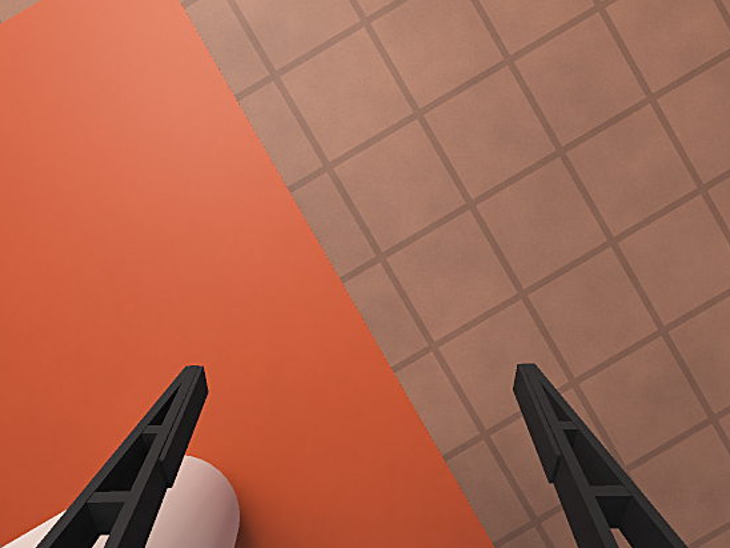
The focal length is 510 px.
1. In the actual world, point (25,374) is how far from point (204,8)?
19.8cm.
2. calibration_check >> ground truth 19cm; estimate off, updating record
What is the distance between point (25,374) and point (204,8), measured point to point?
19cm.
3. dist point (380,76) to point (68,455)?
23.1cm.
